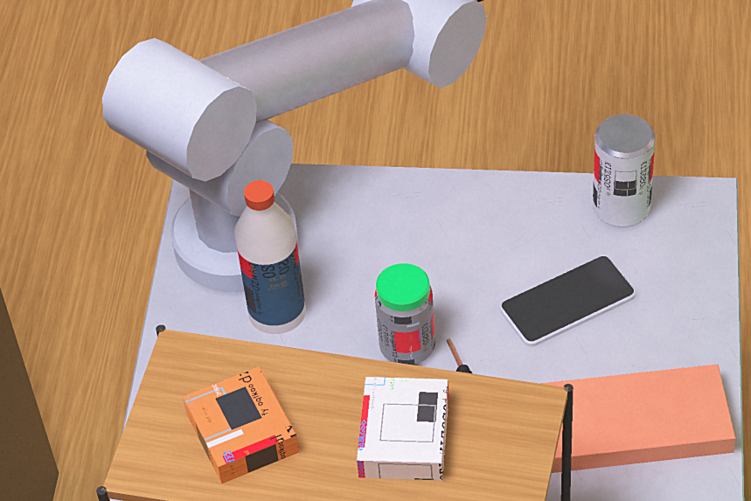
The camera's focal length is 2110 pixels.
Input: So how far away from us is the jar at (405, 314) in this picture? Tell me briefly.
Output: Its depth is about 219 cm.
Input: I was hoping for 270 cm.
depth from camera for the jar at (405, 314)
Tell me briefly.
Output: Maybe 219 cm.
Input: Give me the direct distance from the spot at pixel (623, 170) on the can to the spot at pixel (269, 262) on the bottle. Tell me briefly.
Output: Just about 40 cm.
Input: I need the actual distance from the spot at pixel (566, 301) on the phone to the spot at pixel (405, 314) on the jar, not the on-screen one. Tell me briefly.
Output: Looks like 21 cm.
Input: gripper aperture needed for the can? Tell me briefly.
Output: I'd estimate 6 cm.
